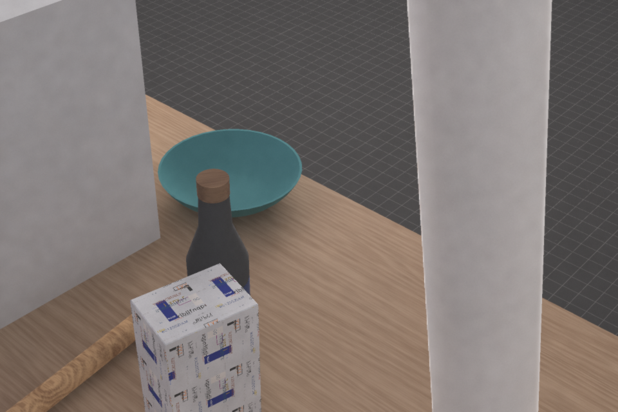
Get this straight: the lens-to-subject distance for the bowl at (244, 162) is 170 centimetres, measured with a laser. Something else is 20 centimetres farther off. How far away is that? 190 centimetres
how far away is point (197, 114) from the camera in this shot 355 centimetres
